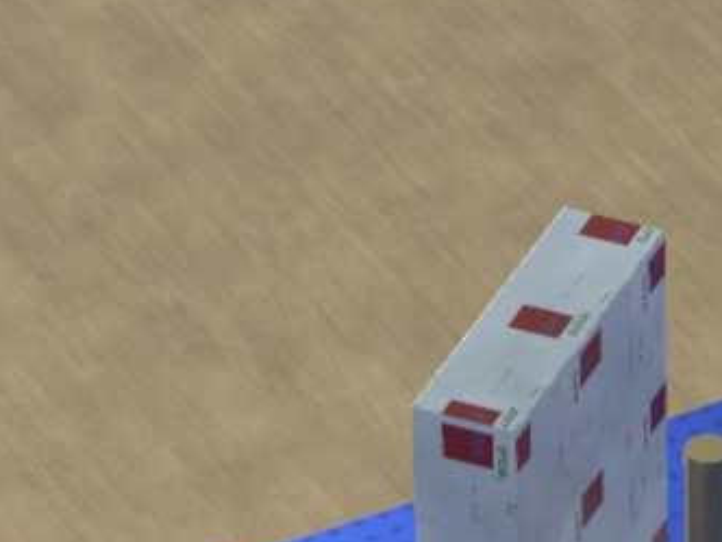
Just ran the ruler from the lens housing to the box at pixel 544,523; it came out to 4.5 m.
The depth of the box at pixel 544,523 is 4.5 m.
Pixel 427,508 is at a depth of 4.5 m.
